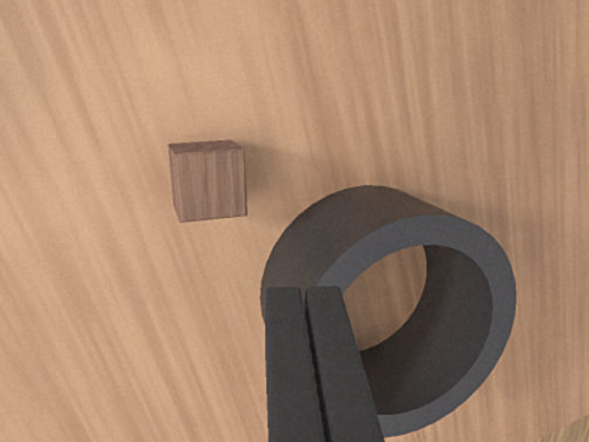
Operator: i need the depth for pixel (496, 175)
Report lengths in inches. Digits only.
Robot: 9.7
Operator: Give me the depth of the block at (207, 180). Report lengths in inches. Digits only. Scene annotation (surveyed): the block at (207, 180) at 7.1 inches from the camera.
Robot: 7.1
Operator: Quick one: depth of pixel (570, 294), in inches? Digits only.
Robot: 11.8
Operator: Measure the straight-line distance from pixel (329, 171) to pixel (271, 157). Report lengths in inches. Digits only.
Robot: 1.1
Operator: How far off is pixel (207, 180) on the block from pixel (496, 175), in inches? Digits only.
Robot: 6.1
